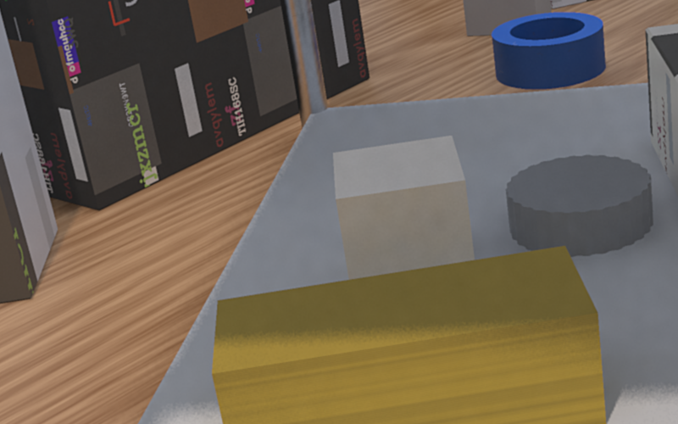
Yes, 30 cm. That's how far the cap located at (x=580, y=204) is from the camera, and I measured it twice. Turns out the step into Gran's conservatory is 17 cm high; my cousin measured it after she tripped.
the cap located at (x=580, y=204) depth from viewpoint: 30 cm
